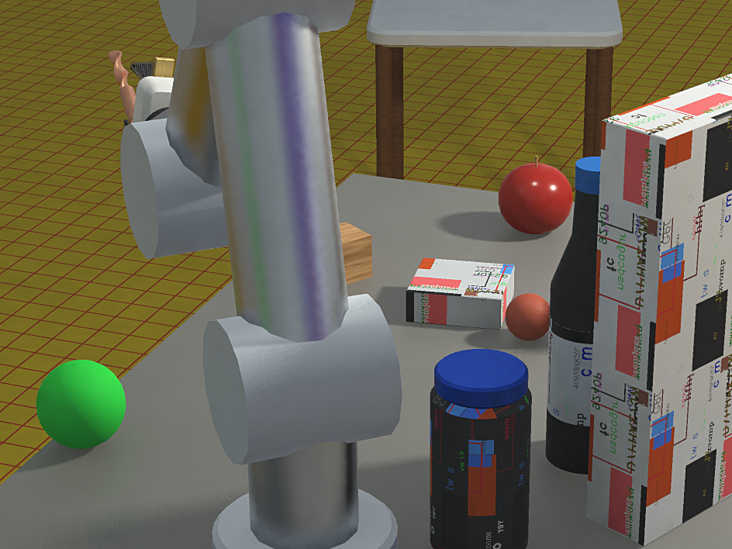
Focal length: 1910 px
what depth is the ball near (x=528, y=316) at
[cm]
around 158 cm
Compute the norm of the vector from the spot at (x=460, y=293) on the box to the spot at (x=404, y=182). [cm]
around 34.5 cm
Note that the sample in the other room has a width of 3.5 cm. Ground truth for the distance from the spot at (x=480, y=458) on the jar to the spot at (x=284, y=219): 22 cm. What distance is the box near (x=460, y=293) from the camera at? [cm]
around 170.1 cm
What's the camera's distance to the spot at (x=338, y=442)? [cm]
around 127.5 cm
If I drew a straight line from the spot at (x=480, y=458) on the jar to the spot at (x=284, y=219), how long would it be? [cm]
22 cm
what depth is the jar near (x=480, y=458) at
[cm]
around 130.2 cm
